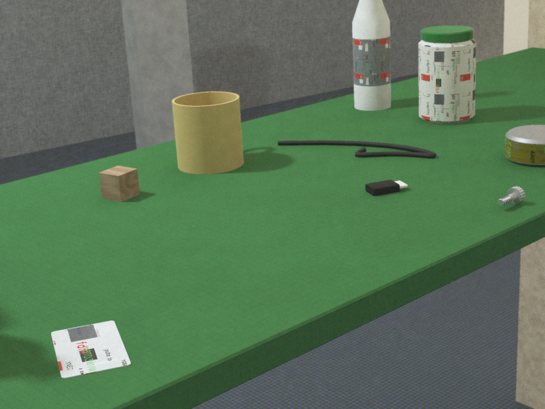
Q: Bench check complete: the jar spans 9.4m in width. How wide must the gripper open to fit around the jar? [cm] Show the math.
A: 9.4m can't be right, so I'll go by the picture.
Distance from the camera ≈ 137.1 cm
Opposite edges: (419, 75), (475, 75)
Size in pixels = 475 − 419 = 56 px
Focal length ≈ 920 px
True size = distance from the camera × size in pixels / focal length = 137.1 × 56 / 920 = 8.3 cm
